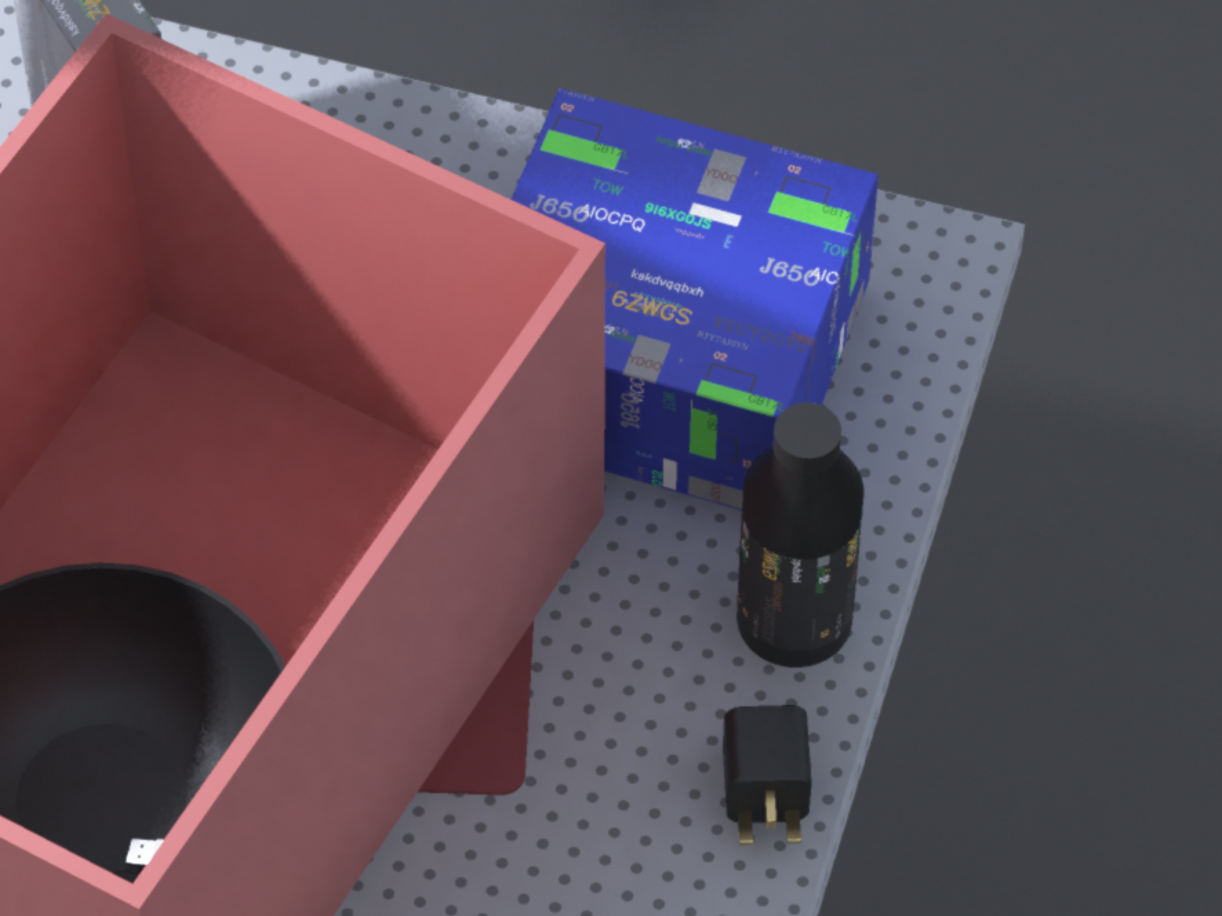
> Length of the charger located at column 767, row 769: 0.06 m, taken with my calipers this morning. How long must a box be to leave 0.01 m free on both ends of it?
0.08 m.
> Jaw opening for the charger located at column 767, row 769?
~0.04 m.
